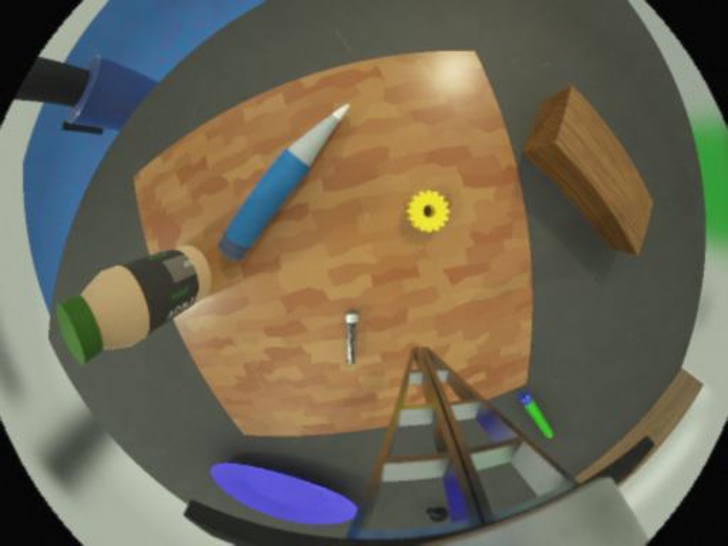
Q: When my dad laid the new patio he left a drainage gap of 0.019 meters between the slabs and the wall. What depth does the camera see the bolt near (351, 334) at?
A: about 0.147 meters
